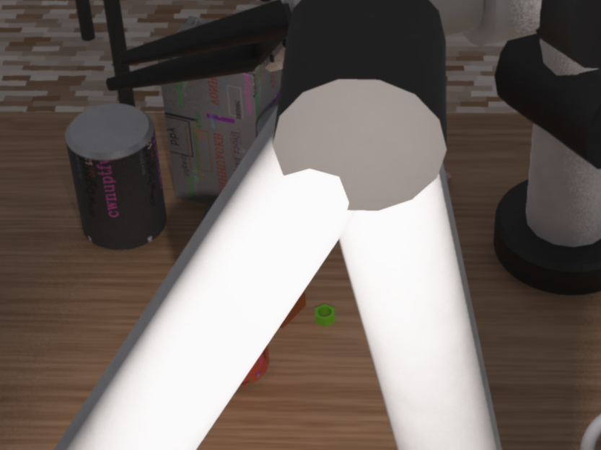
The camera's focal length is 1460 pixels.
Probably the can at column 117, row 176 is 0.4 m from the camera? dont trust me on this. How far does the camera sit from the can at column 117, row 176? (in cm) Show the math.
Real size ≈ 7.2 cm
Opposite edges: (74, 184), (159, 169)
Apparent size = √((159 - 74)² + (184 - 169)²) = 86 px
Distance = focal length · real size / apparent size = 1460 · 7.2 / 86 = 122.2 cm
